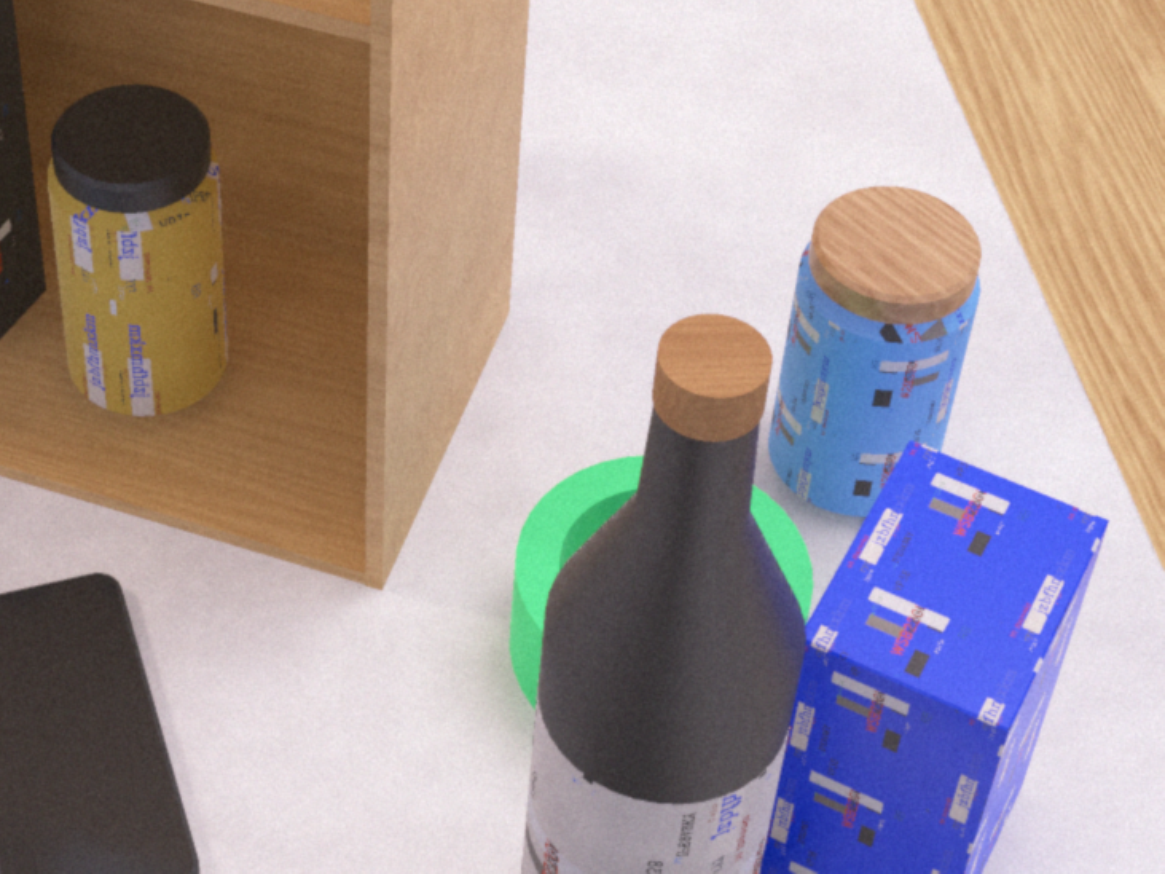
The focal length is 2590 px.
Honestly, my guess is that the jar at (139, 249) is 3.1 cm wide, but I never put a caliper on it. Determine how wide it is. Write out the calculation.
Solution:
Distance from the camera ≈ 99.8 cm
Opposite edges: (56, 254), (222, 246)
Size in the image = √((222 - 56)² + (254 - 246)²) = 166 px
Real size = distance from the camera × size in the image / focal length = 99.8 × 166 / 2590 = 6.4 cm
